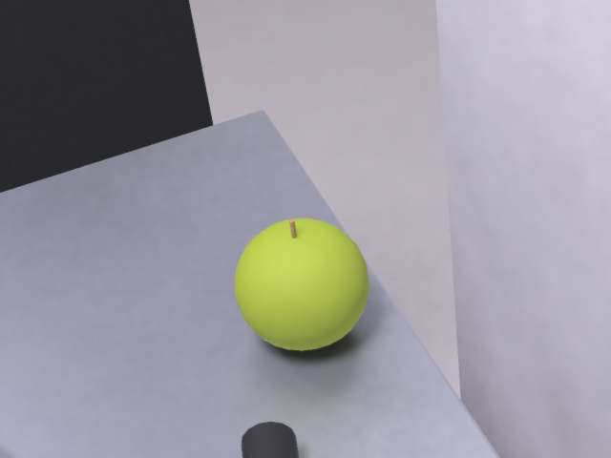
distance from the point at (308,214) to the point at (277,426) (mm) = 179
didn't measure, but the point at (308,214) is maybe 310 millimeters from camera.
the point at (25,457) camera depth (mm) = 631
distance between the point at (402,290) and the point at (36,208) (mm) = 1174
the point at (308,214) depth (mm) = 747
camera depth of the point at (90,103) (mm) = 1026
